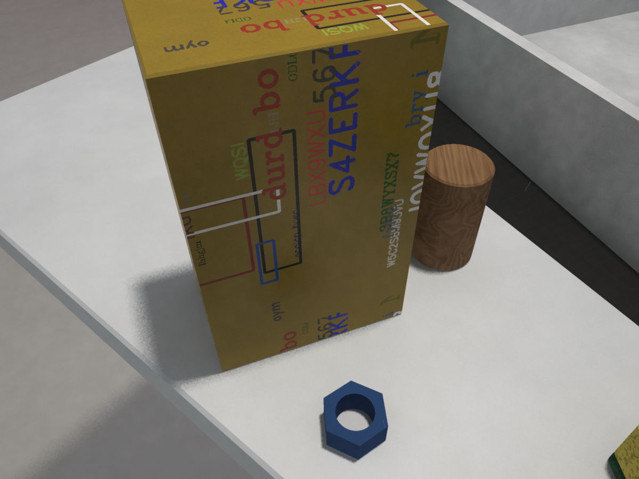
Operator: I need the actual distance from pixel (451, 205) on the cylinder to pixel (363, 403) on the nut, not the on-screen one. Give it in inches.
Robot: ~4.1 in
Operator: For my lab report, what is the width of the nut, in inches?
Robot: It measures about 1 in.
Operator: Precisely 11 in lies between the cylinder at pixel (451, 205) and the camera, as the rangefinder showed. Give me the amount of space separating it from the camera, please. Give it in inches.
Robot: 11 in from the camera.
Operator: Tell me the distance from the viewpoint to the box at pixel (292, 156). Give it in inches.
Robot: The camera is 7.6 in from the box at pixel (292, 156).
